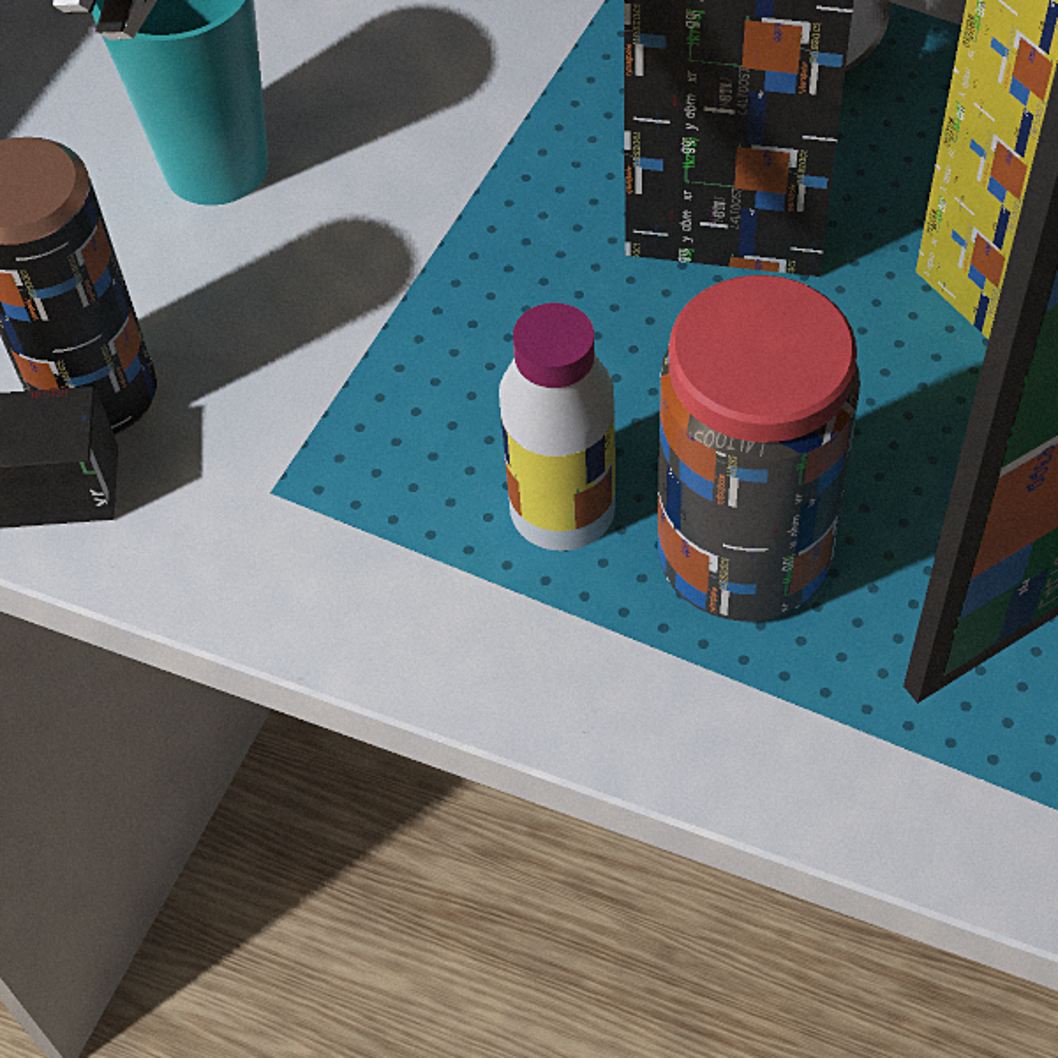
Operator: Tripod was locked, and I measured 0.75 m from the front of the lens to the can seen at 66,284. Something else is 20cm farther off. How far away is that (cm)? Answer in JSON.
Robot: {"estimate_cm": 95}
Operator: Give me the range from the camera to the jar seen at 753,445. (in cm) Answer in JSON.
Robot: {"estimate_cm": 69.2}
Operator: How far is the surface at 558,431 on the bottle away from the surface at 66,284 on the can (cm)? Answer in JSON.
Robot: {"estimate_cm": 19.6}
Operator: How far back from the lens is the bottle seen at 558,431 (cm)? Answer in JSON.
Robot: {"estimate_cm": 74.2}
